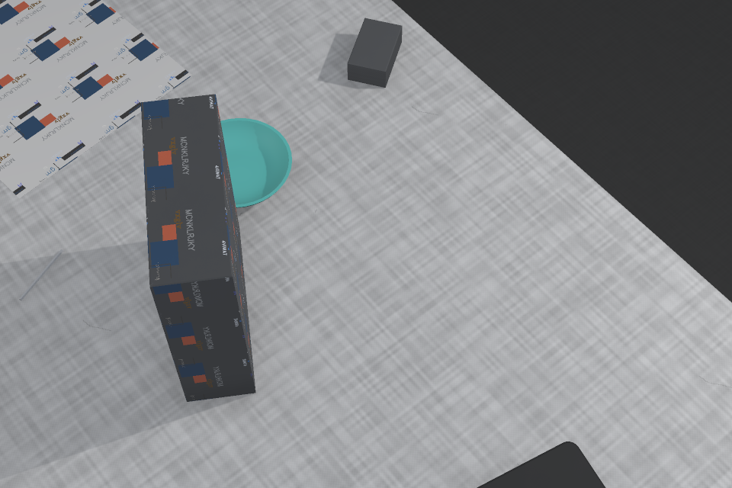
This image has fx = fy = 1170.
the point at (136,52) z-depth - 1176mm
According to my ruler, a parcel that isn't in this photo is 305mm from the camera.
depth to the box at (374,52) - 1140mm
